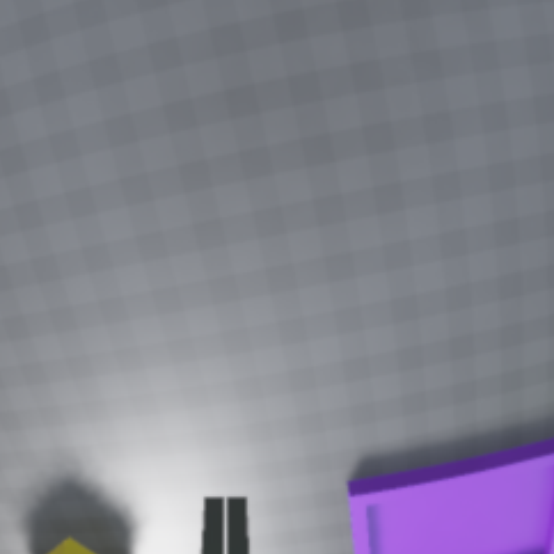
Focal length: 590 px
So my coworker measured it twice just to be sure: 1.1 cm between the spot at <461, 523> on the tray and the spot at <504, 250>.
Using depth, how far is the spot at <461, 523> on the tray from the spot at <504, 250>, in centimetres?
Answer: I think there's been a mix-up: it looks like 15.4 cm, not 1.1 cm.
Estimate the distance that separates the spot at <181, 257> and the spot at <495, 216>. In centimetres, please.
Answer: 13.3 cm.
